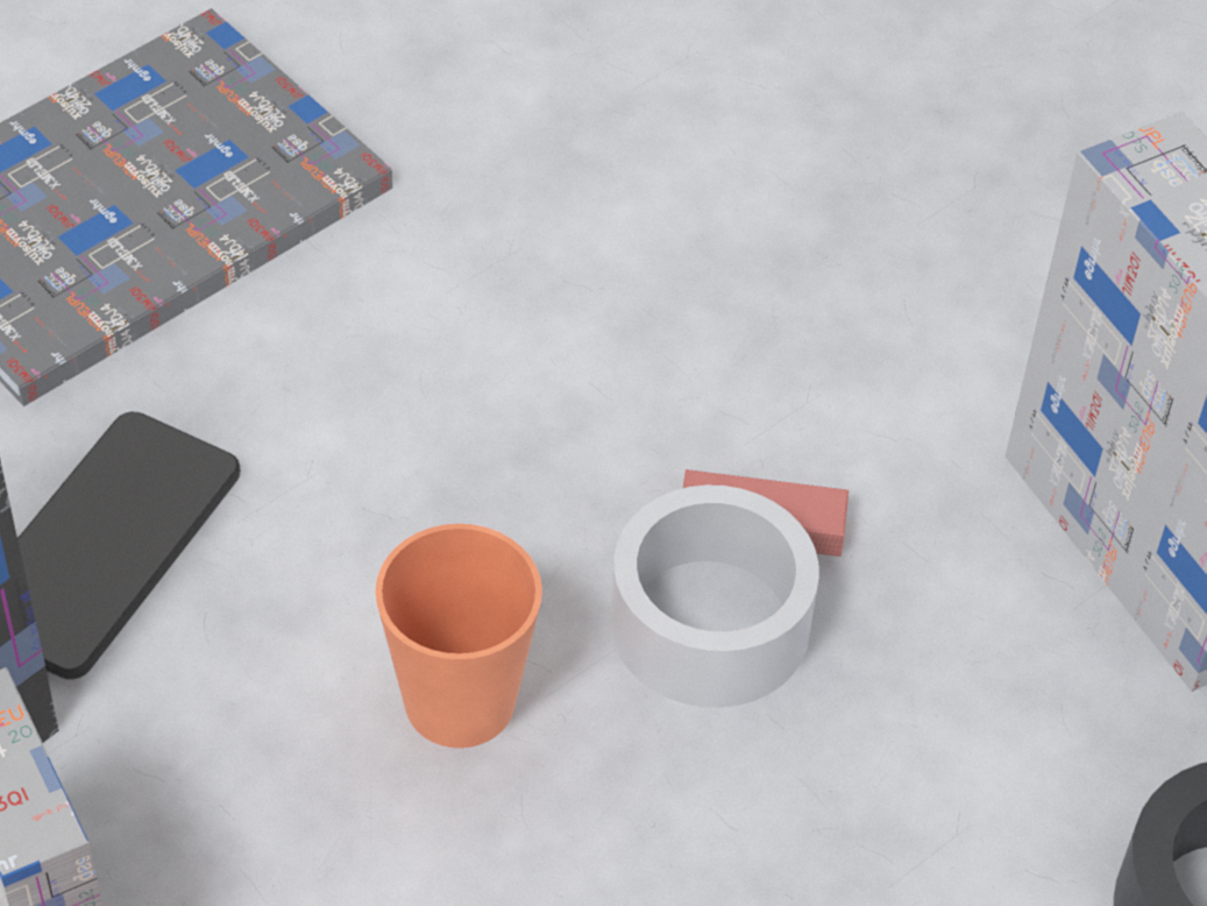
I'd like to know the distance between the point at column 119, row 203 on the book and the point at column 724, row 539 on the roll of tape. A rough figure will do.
~39 cm
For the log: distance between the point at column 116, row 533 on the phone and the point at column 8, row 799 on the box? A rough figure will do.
~29 cm
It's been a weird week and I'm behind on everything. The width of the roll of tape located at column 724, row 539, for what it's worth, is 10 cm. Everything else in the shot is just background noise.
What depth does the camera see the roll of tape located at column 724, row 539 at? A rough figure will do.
~145 cm
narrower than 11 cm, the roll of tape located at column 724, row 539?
Yes
